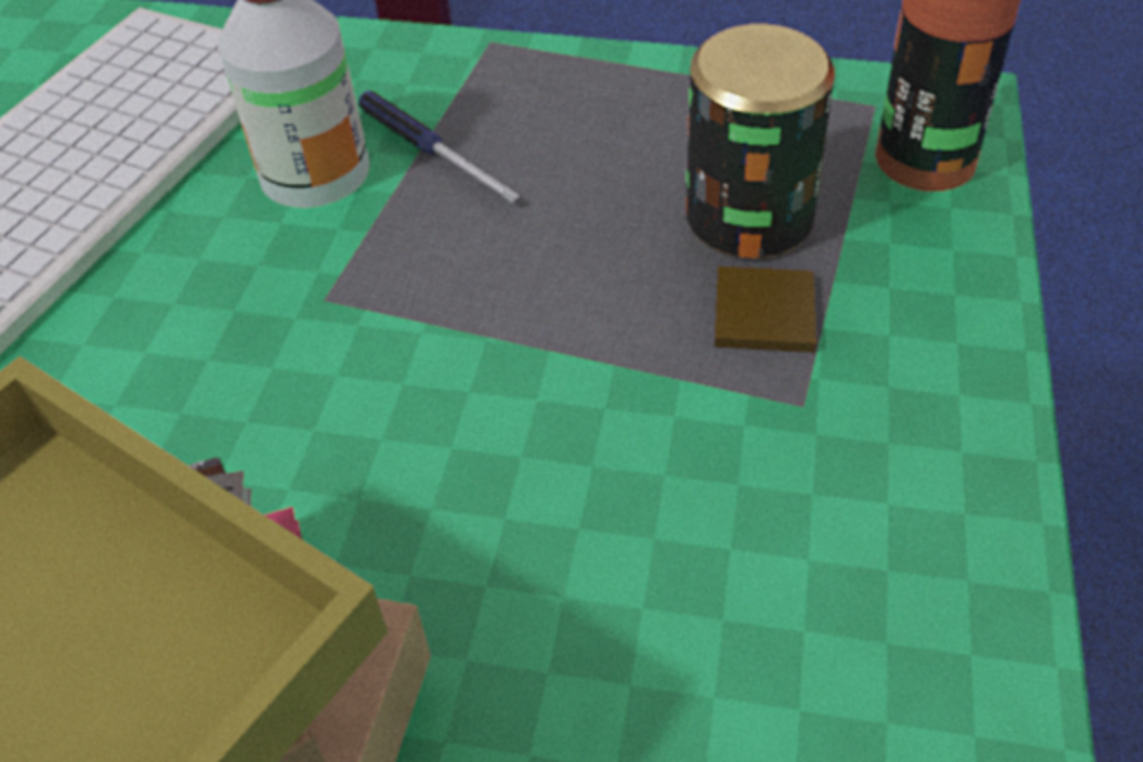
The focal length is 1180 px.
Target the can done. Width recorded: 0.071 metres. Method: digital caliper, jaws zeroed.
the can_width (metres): 0.071
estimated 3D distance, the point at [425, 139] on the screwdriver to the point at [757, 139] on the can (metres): 0.225
